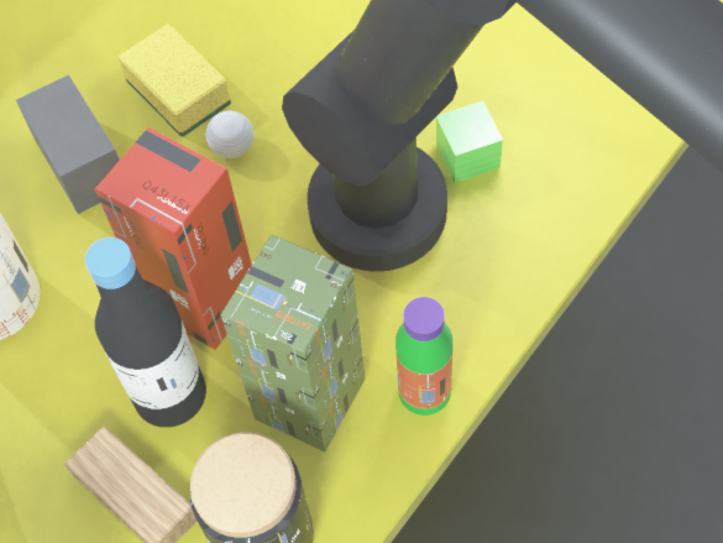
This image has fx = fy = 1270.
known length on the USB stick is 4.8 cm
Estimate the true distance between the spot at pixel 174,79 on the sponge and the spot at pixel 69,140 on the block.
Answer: 11.6 cm
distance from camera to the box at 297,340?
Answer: 86 cm
